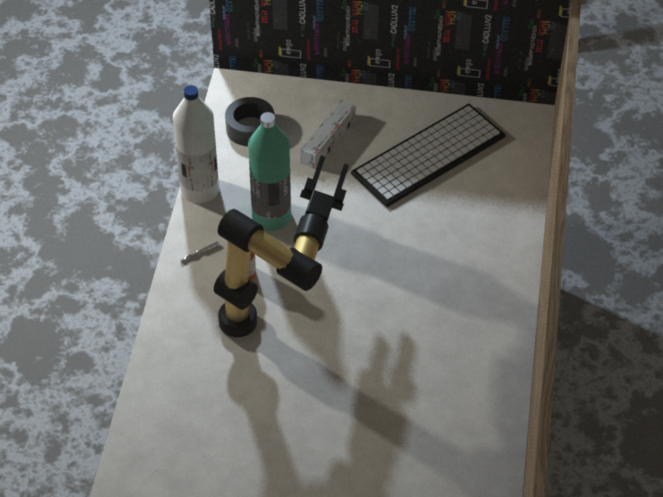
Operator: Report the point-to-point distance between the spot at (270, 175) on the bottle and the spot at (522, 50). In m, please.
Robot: 0.7 meters
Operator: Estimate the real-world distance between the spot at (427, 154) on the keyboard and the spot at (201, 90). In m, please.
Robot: 1.4 meters
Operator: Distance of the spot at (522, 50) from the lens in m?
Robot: 3.6 meters
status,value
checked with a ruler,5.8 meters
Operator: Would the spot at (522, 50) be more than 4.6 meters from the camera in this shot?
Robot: yep
